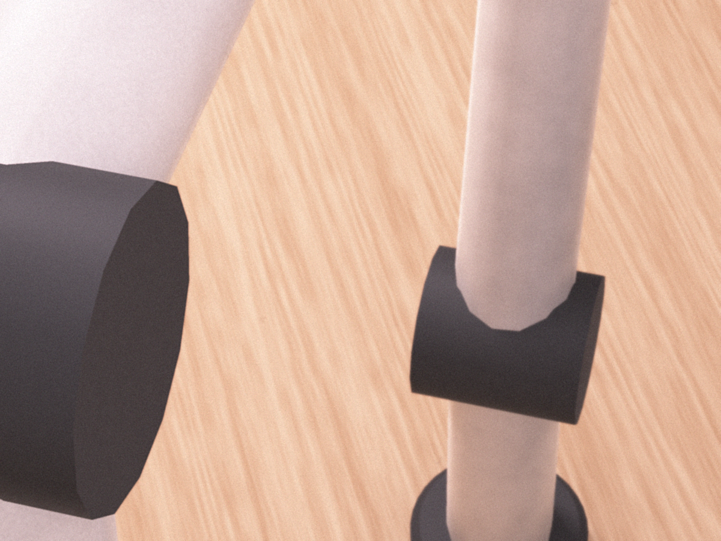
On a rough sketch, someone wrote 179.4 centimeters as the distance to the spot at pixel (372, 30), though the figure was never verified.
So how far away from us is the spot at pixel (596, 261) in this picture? about 105.9 centimeters
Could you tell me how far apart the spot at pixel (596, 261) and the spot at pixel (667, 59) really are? about 14.6 centimeters
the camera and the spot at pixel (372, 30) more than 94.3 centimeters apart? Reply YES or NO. YES
